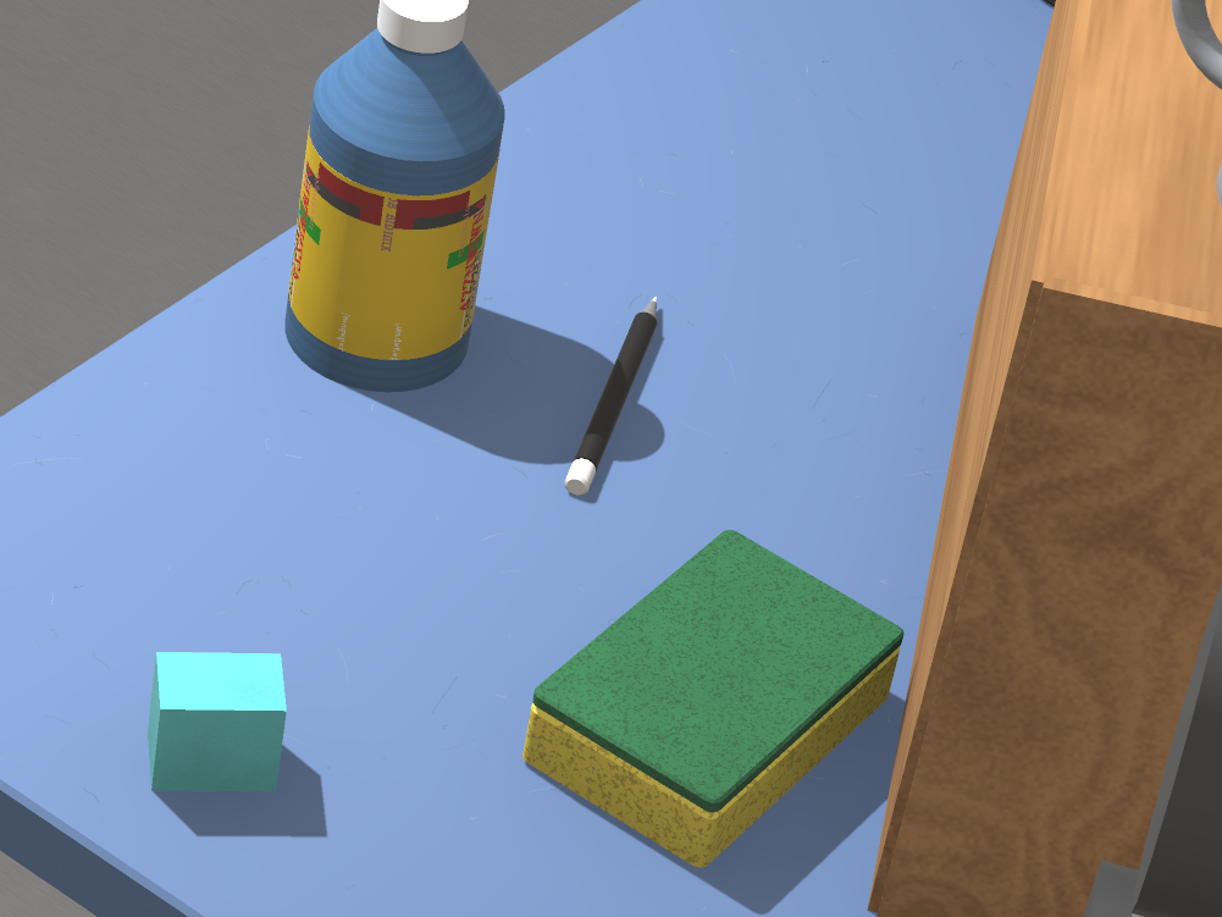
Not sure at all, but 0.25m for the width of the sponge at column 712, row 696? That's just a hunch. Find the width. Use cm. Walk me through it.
Distance from the camera: about 141.8 cm
Endpoints: (633, 608), (794, 783)
Span in pixels = sqrt((794 - 633)^2 + (783 - 608)^2) = 238 px
Focal length: about 4320 px
Real span = distance from the camera * span in pixels / focal length = 141.8 * 238 / 4320 = 7.8 cm
